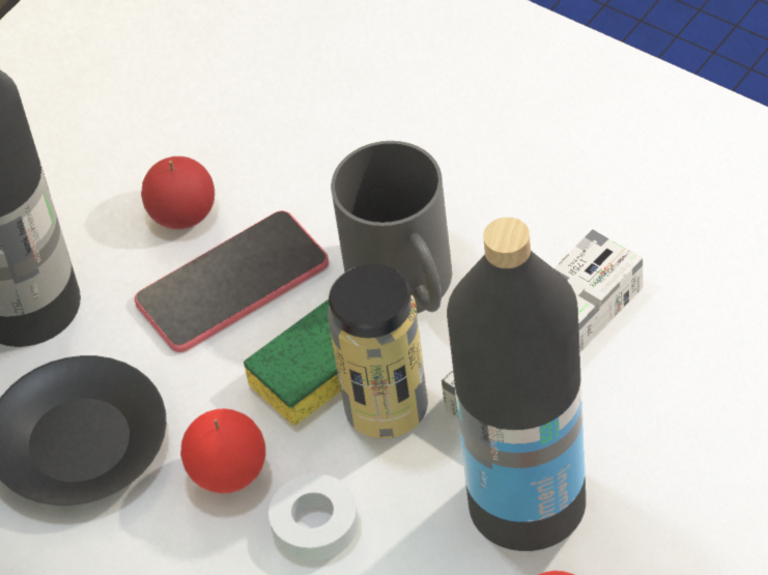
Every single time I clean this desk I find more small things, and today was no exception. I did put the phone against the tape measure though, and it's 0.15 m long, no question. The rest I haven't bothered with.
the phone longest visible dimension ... 0.15 m
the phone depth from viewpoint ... 1.99 m
